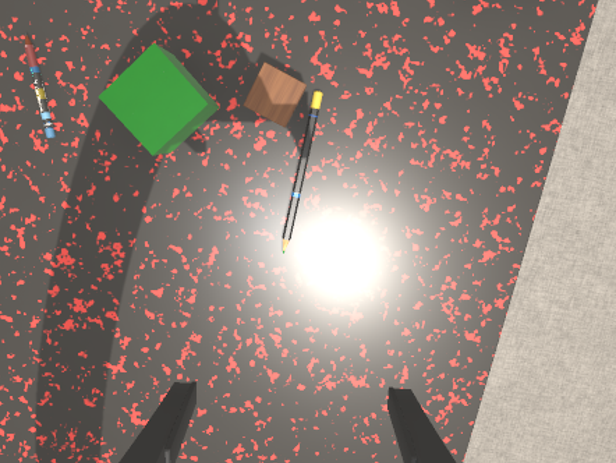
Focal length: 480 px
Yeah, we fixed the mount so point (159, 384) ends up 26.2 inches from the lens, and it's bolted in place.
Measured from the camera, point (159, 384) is 26.2 inches away.
